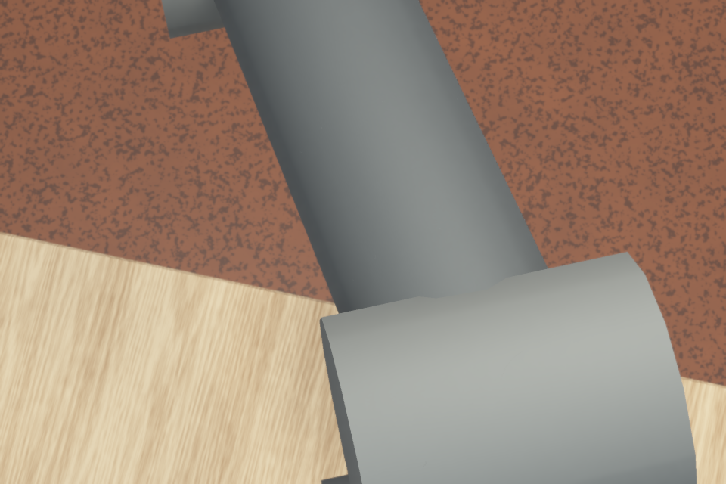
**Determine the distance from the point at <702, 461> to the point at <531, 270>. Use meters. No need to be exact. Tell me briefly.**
About 0.55 metres.

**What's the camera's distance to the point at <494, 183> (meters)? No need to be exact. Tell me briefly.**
Depth: 0.61 metres.

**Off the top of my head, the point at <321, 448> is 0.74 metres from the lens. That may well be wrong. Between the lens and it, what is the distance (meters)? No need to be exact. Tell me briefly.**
Somewhere near 1.11 metres.

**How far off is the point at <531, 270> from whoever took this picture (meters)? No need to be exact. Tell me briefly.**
About 0.59 metres from the camera.

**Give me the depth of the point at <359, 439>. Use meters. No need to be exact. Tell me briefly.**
The point at <359, 439> sits about 0.54 metres away.

